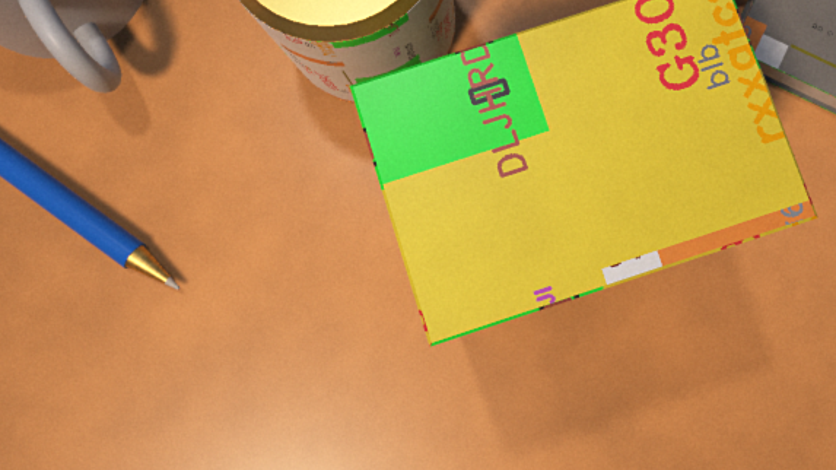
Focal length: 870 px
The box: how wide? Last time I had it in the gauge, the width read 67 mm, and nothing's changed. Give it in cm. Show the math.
True size = 6.7 cm, as given
So the width is 6.7 cm.
